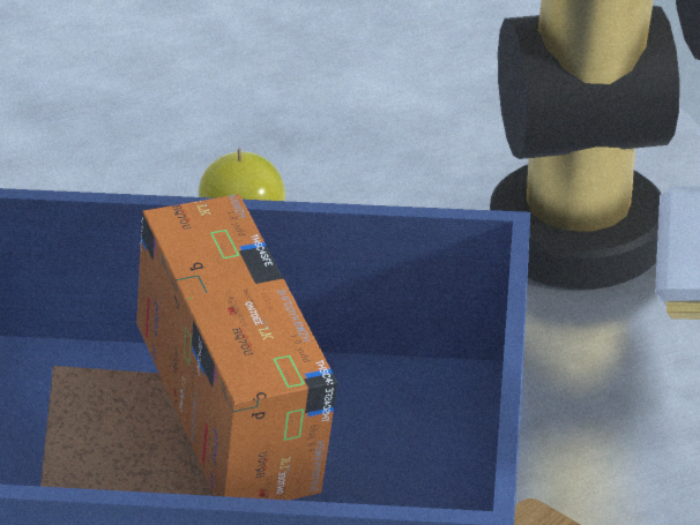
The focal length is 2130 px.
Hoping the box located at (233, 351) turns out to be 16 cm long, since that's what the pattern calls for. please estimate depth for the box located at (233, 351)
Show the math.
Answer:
Physical span ≈ 18.8 cm
Edges: (171, 206), (301, 497)
Apparent span = sqrt((301 - 171)^2 + (497 - 206)^2) = 319 px
Distance = focal length * physical span / apparent span = 2130 * 18.8 / 319 = 125.5 cm
